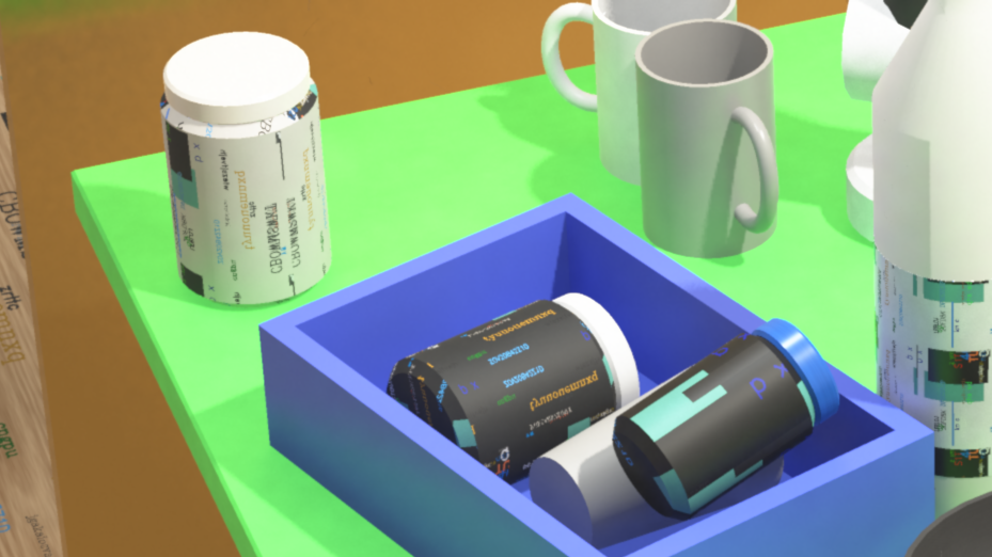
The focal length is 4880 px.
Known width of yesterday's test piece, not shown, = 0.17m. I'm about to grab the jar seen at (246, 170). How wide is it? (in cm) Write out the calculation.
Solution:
Distance ~ 263.3 cm
Endpoints: (167, 178), (322, 161)
Size in pixels = sqrt((322 - 167)**2 + (178 - 161)**2) = 156 px
True size = distance * size in pixels / focal length = 263.3 * 156 / 4880 = 8.4 cm
